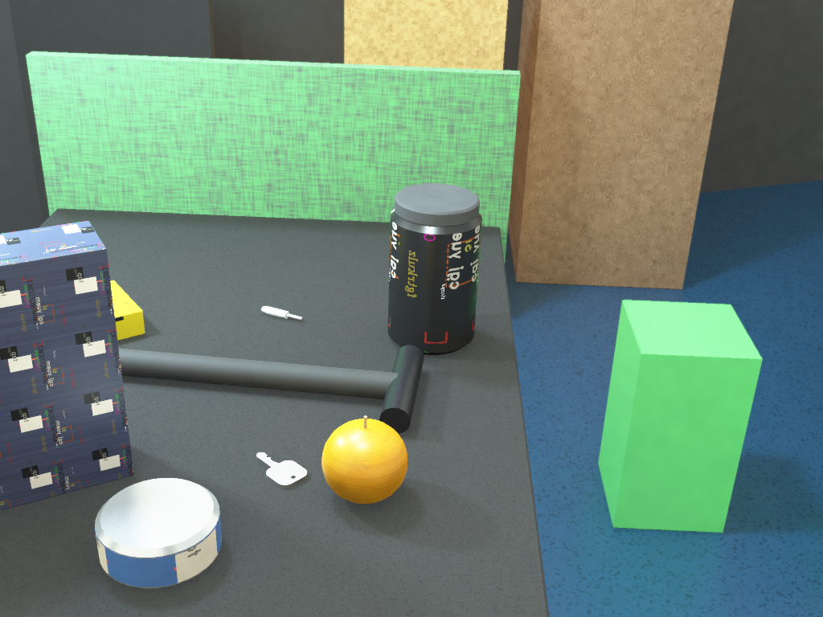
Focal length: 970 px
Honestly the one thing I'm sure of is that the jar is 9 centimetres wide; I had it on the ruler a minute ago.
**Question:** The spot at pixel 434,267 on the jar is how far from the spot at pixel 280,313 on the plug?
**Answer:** 20.5 centimetres

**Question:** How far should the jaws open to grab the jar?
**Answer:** 9 centimetres

